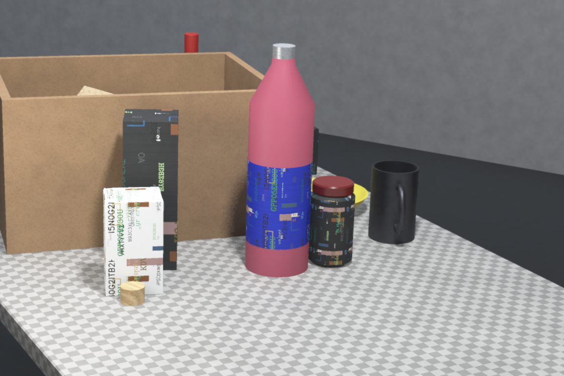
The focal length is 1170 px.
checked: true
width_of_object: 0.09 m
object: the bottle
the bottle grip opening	0.09 m.
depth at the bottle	1.62 m.
